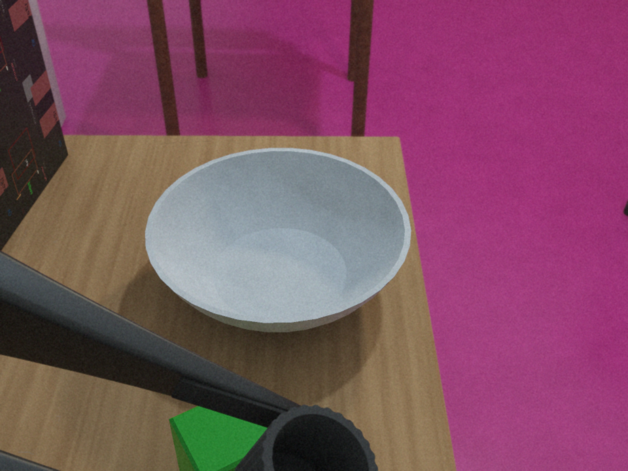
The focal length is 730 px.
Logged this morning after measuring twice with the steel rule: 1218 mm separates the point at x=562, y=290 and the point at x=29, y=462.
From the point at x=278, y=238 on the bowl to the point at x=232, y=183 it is 40 mm.
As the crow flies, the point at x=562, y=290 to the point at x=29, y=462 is 1218 mm.
